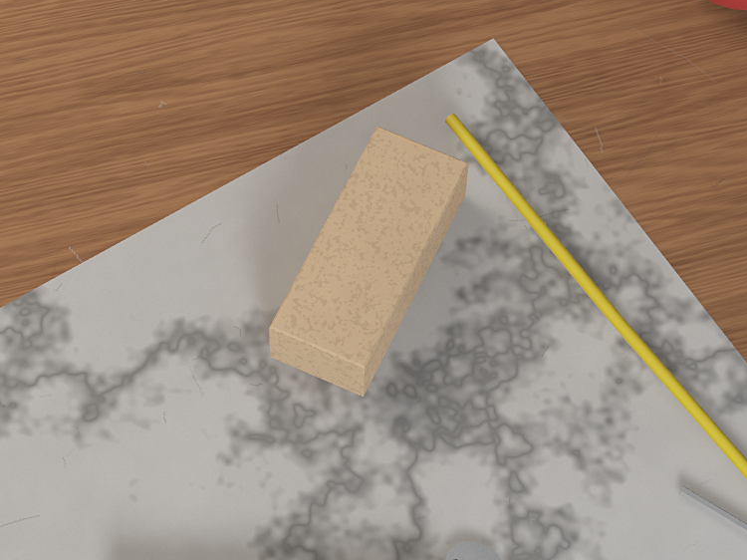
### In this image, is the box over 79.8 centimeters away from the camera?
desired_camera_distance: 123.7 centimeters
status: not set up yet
Yes.

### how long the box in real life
Roughly 10.9 centimeters.

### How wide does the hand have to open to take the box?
Roughly 4.7 centimeters.

